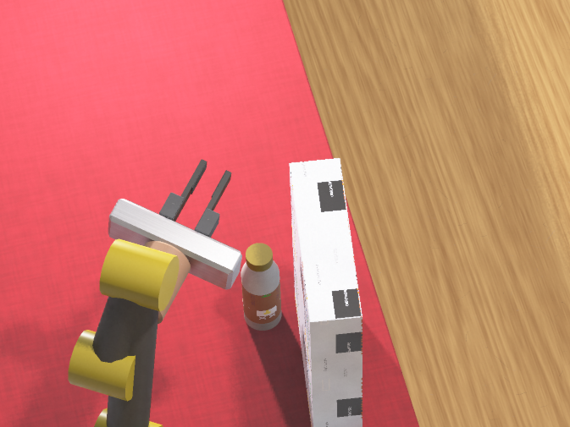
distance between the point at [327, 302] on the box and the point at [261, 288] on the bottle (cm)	23
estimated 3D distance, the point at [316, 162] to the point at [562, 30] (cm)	151
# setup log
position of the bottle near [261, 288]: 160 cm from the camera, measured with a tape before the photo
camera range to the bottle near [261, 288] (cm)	160
